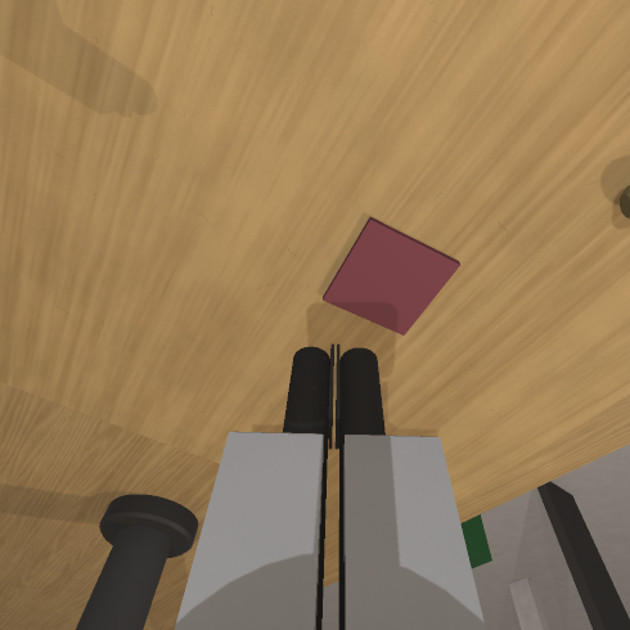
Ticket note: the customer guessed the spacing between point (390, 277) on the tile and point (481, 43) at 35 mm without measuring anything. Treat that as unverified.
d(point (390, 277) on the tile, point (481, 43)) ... 110 mm
